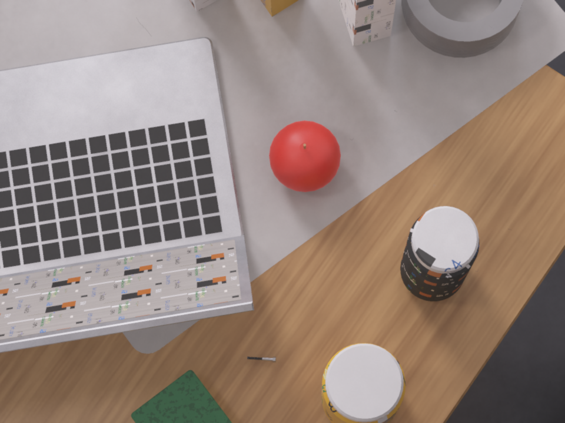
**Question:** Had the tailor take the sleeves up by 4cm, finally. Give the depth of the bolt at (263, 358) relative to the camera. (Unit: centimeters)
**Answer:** Approx. 142 centimetres.

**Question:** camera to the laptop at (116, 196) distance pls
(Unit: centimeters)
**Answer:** Approx. 145 centimetres.

